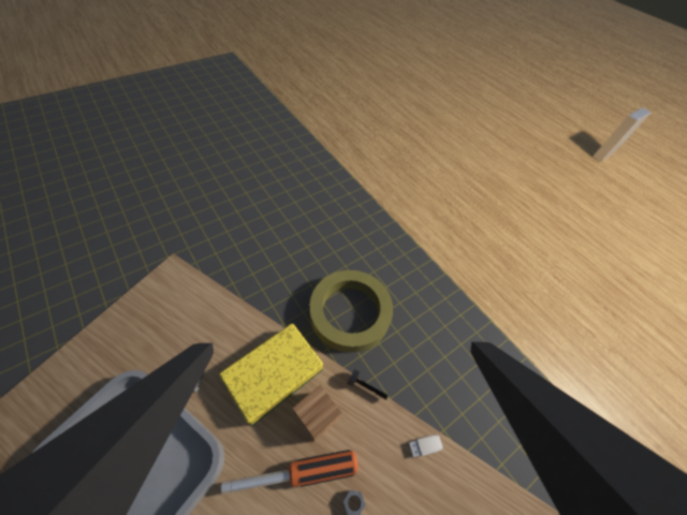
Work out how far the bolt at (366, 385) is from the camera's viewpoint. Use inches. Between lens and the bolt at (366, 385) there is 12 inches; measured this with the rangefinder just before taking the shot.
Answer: 12
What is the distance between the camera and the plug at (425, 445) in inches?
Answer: 11.1
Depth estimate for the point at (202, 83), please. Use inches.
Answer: 23.2
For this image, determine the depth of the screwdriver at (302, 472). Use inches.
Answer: 10.1
